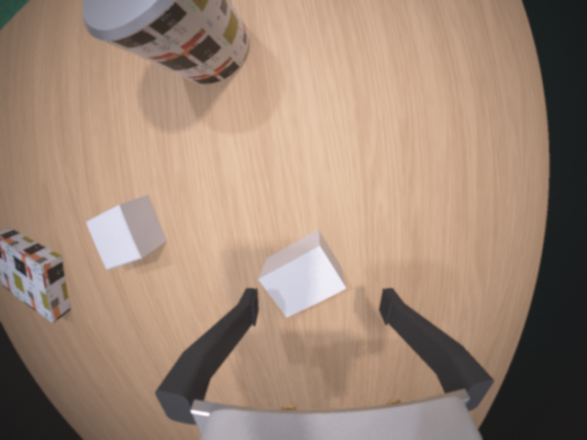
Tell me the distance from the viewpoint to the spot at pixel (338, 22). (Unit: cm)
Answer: 17.8 centimetres
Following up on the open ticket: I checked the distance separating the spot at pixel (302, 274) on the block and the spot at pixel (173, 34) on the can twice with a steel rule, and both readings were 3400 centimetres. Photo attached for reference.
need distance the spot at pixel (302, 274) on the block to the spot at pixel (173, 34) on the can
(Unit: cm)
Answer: That 3400 centimetres doesn't fit this picture. I'd estimate 16.9 centimetres.
